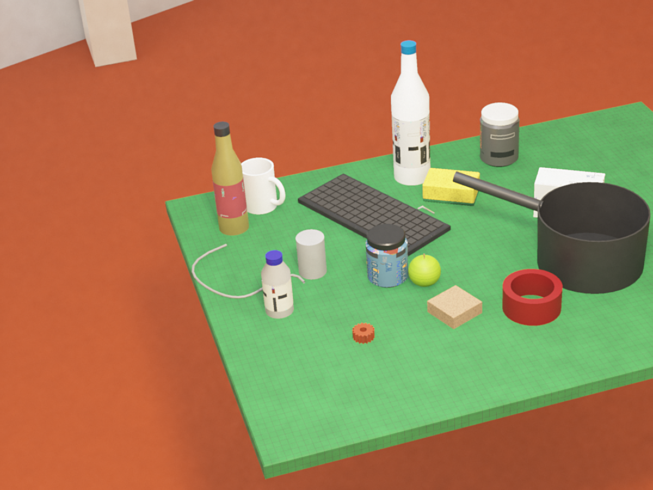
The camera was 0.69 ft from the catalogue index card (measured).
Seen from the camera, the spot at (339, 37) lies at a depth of 15 ft.
